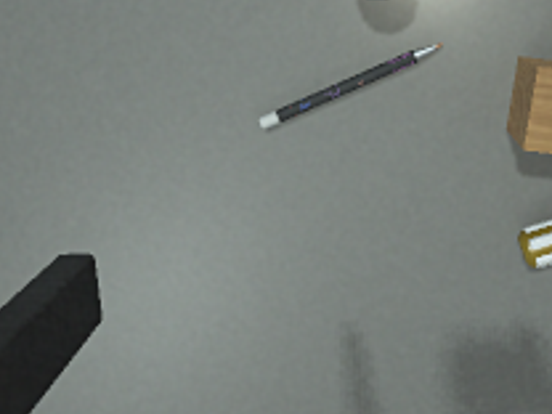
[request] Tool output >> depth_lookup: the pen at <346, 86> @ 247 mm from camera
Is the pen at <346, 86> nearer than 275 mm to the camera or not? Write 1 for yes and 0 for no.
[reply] 1
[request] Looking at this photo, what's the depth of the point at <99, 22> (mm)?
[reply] 261
